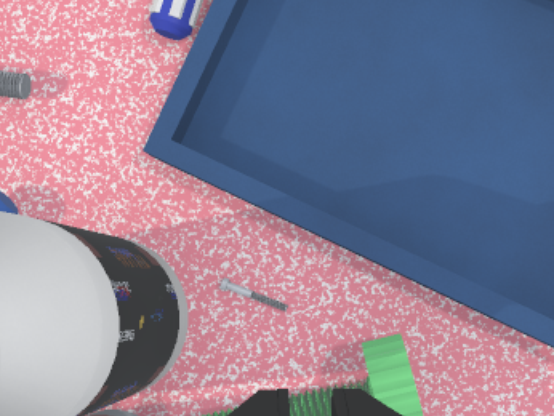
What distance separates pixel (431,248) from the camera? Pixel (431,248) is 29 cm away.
29 cm
